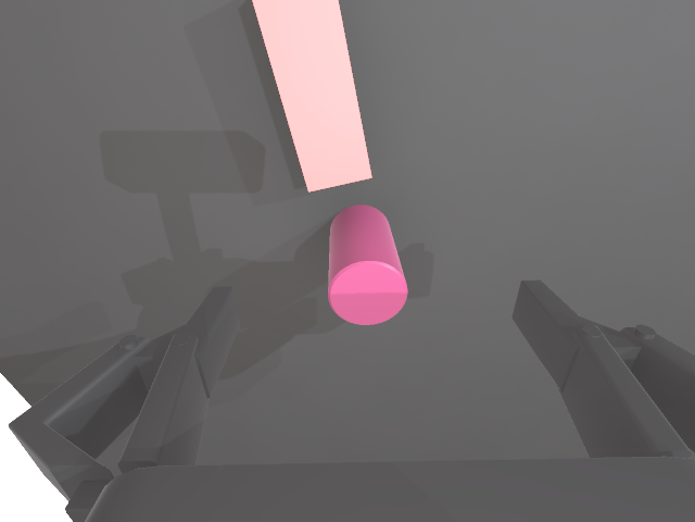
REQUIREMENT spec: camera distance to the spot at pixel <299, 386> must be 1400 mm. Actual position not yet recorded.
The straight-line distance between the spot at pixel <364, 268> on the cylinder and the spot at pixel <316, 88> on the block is 72 mm.
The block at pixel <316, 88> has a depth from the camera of 138 mm.
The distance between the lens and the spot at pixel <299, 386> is 264 mm.
